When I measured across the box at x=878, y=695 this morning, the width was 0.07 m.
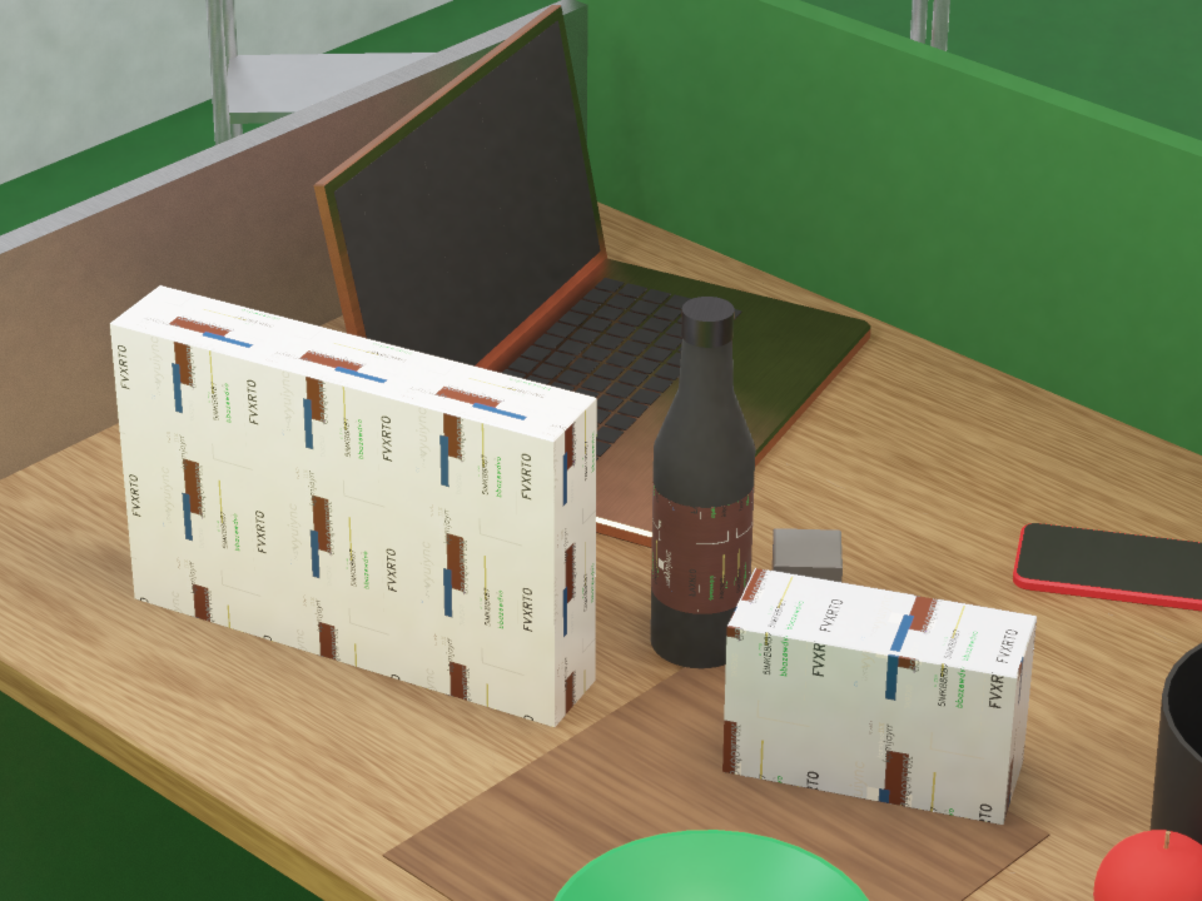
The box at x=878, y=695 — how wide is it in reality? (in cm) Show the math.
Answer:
Real span = 7.0 cm, as given
There's nothing to calculate: the width is 7.0 cm.
